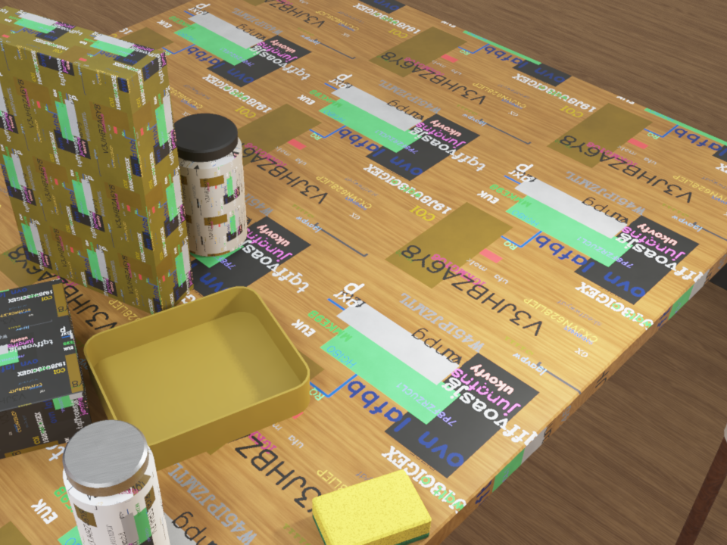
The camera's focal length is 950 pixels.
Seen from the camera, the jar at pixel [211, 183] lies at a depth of 0.991 meters.
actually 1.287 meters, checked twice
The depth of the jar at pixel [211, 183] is 1.287 meters.
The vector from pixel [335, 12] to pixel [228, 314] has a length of 0.905 meters.
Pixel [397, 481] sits 1.059 meters from the camera.
